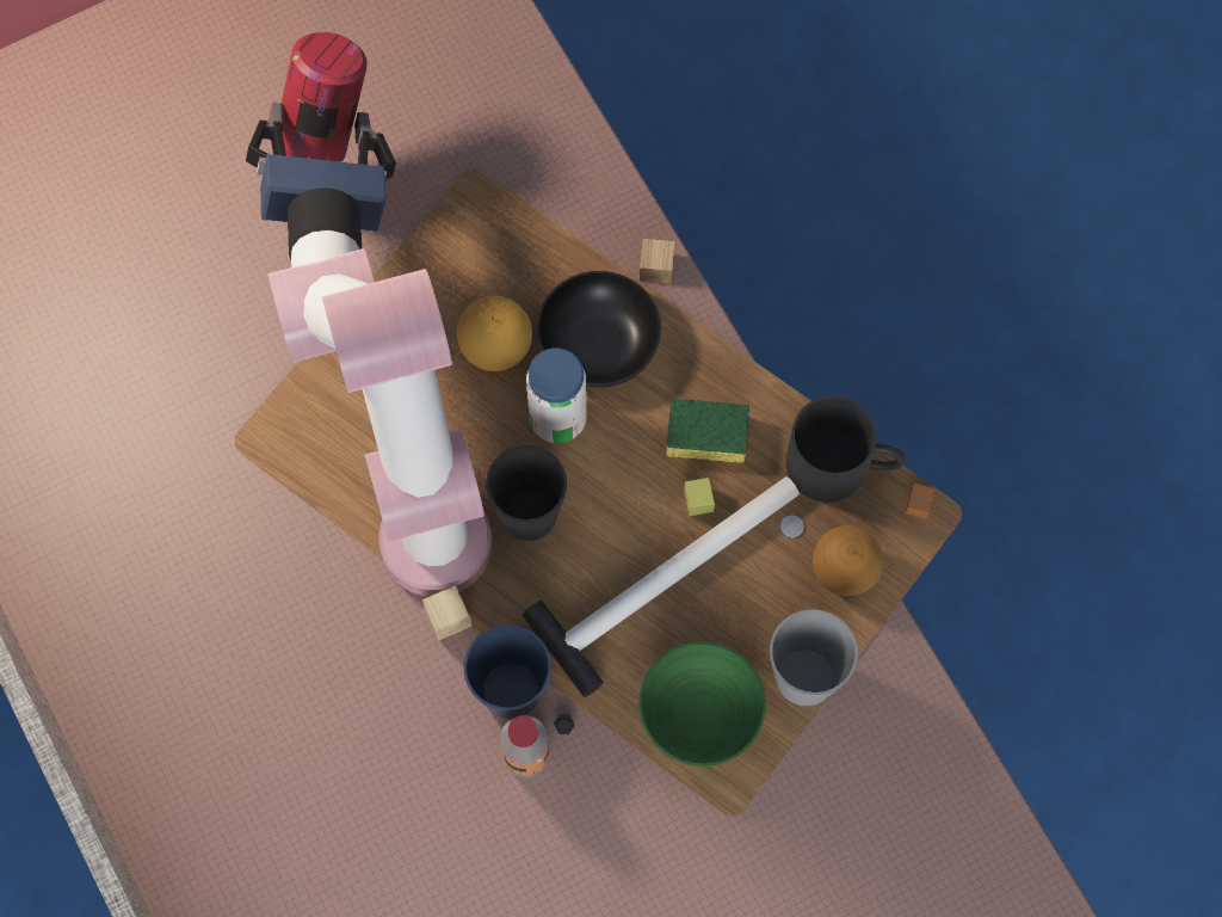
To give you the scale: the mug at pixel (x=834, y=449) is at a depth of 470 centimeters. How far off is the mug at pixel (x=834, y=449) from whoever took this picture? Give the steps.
Depth = 470.0 cm (from the question)
Answer: 470.0 cm
